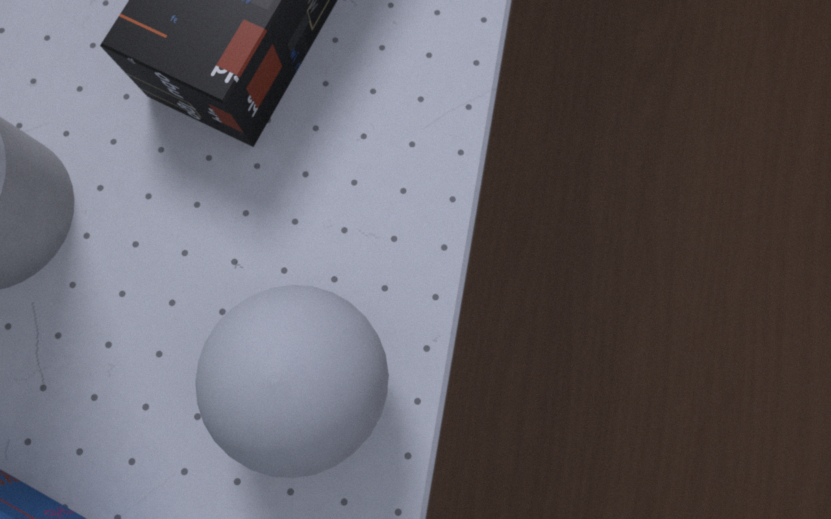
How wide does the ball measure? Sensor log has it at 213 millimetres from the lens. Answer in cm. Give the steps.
Distance from the camera: about 21.3 cm (given)
Edge pixels: (224, 316), (360, 446)
Apparent size = sqrt((360 - 224)^2 + (446 - 316)^2) = 188 px
Focal length: about 640 px
Actual size = distance from the camera * apparent size / focal length = 21.3 * 188 / 640 = 6.3 cm
